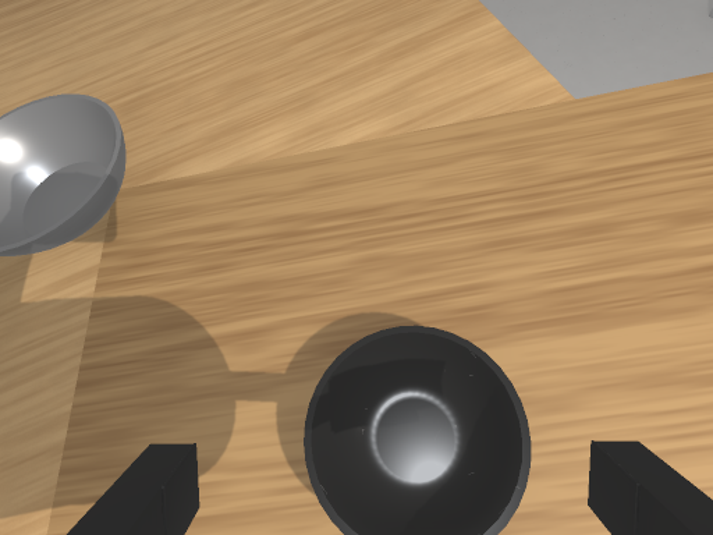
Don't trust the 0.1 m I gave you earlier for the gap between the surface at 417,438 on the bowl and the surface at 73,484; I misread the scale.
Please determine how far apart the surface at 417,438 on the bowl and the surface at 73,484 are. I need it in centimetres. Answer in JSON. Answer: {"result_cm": 16.2}
